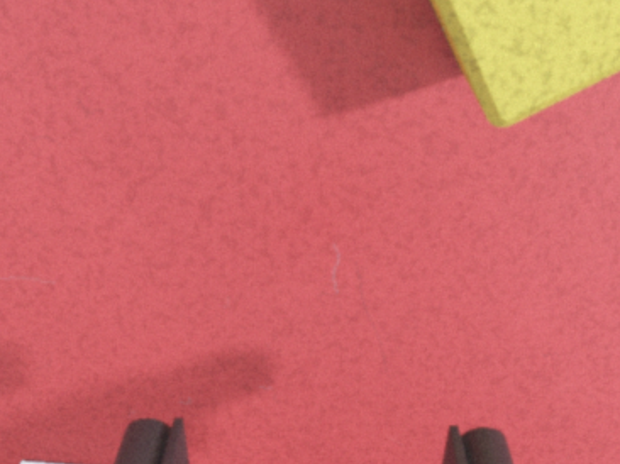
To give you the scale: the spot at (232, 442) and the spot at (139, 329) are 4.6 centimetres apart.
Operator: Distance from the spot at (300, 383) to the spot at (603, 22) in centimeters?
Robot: 11.1 centimetres.
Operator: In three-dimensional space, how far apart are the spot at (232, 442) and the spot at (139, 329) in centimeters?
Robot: 4.6 centimetres.
